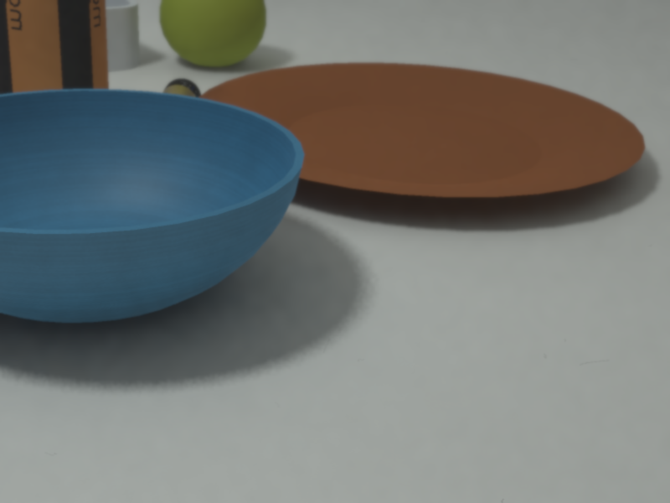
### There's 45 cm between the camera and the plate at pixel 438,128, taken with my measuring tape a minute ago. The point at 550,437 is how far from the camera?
24.2 cm

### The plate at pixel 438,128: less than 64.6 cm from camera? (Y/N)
Y

